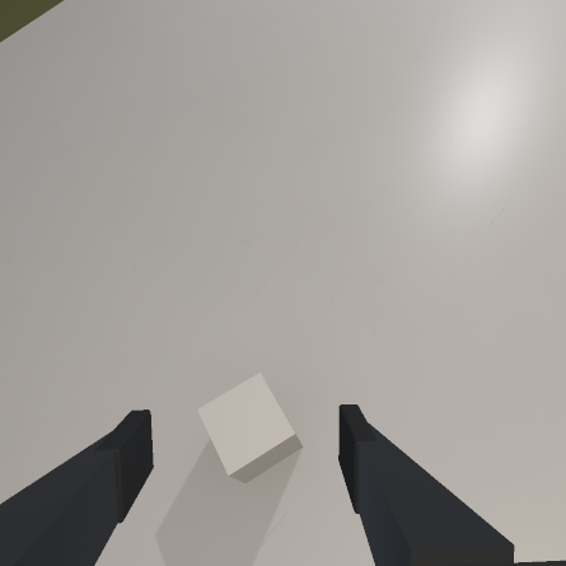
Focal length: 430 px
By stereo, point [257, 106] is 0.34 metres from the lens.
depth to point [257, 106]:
0.34 metres
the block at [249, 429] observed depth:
0.183 metres
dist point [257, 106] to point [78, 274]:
0.181 metres
